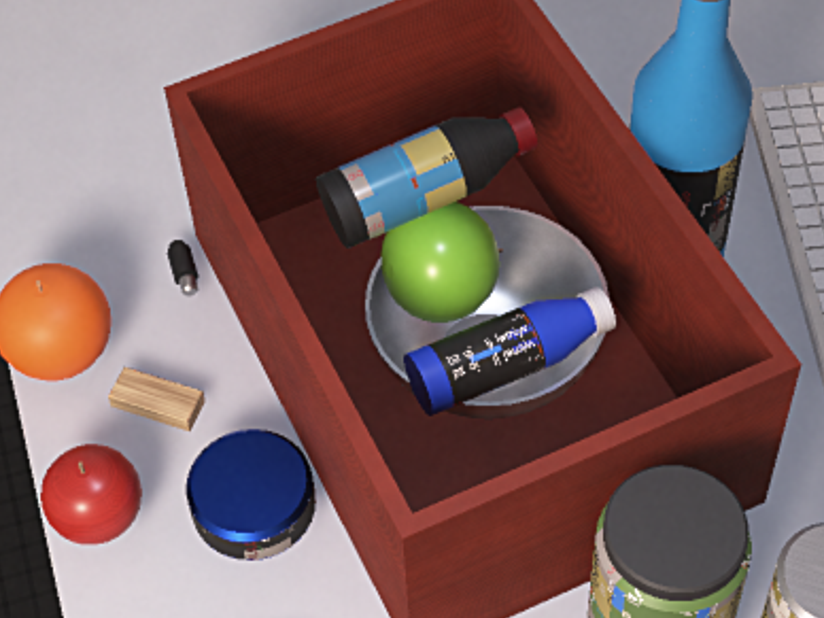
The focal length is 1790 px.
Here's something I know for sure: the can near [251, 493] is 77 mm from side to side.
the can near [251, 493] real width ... 77 mm
